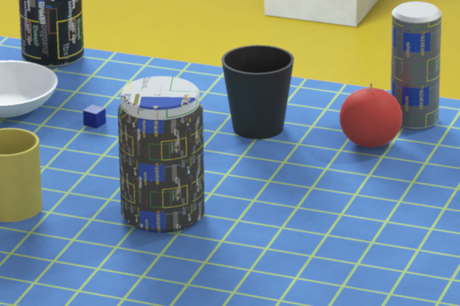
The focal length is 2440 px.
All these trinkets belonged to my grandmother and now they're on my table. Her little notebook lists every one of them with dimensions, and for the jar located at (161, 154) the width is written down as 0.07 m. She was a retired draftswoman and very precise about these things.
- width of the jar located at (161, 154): 0.07 m
